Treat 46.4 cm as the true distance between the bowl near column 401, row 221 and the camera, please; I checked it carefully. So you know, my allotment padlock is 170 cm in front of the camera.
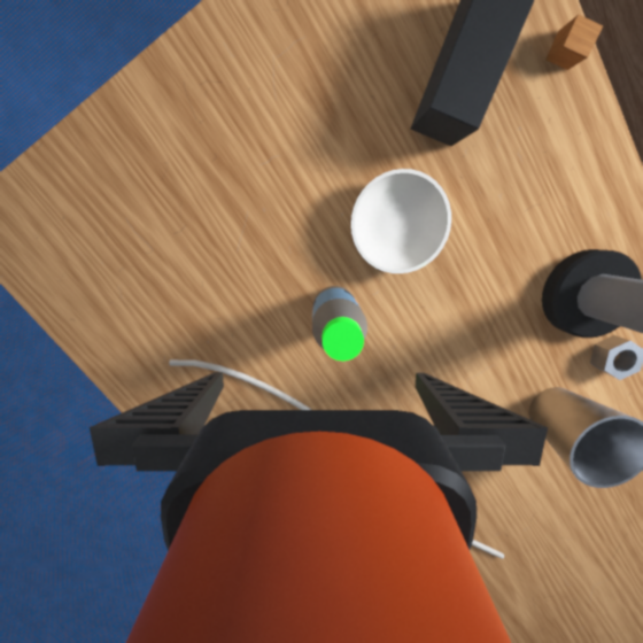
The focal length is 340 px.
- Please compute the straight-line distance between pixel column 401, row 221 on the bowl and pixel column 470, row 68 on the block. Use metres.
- 0.174m
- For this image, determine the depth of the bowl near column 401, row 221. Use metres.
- 0.464m
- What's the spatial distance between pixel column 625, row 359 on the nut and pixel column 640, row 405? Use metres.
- 0.101m
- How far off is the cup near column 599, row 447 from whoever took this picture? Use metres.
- 0.495m
